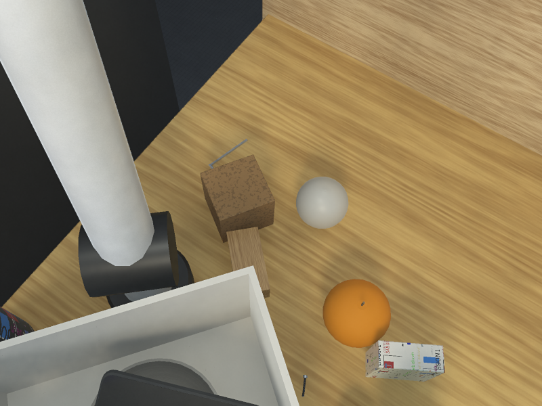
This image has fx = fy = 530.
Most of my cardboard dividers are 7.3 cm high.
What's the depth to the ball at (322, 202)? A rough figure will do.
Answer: 64 cm.
